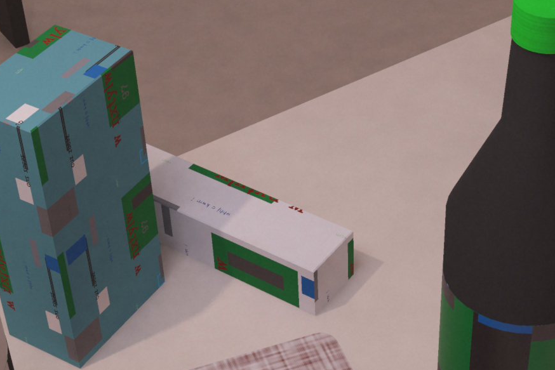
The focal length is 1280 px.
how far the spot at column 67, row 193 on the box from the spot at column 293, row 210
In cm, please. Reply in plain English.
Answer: Around 17.2 centimetres.
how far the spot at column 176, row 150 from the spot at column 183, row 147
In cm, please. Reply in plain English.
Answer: I'd say 1.6 centimetres.
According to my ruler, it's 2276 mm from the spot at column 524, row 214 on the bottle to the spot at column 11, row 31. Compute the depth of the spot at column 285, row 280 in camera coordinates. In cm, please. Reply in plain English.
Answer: 80.4 centimetres from the camera.
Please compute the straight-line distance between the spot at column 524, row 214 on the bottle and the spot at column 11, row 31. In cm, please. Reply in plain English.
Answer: You said it's 227.6 centimetres.
